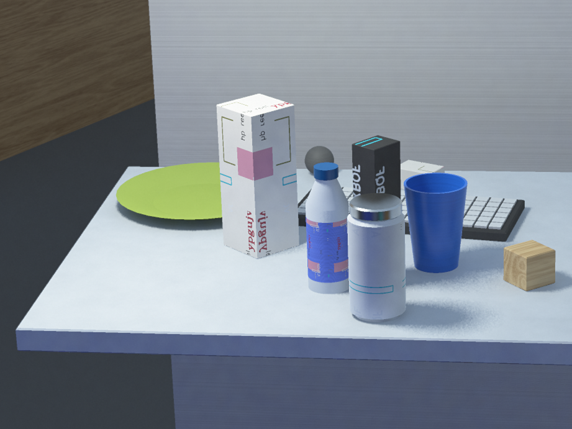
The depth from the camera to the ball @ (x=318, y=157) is 2.67m.
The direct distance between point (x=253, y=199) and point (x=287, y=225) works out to 0.07m.
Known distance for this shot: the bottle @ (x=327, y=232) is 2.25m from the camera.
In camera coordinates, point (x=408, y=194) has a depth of 2.31m.
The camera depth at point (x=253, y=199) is 2.37m.
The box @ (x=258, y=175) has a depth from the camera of 2.36m.
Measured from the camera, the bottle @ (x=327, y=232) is 2.25m away.
